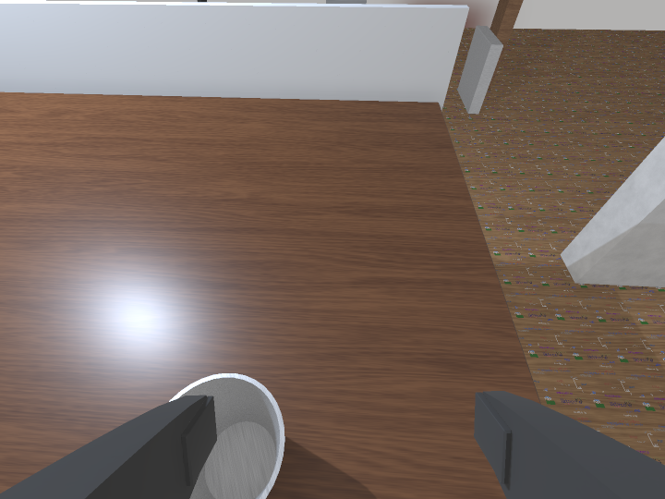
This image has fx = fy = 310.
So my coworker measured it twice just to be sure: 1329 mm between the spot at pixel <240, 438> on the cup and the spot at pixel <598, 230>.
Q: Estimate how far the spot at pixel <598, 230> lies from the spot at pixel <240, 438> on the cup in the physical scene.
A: 1329 mm.
